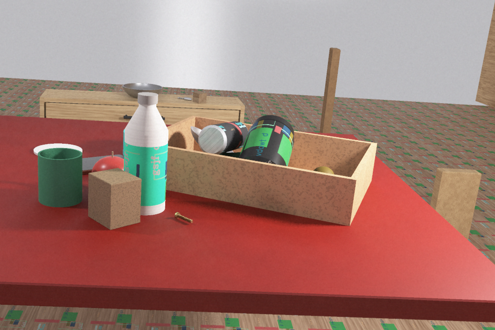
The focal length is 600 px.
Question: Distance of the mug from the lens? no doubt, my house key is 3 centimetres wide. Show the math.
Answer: True span ≈ 6.5 cm
Opposite edges: (38, 177), (82, 177)
Apparent span = 82 - 38 = 44 px
Distance from the camera = focal length · true span / apparent span = 600 · 6.5 / 44 = 88.6 cm
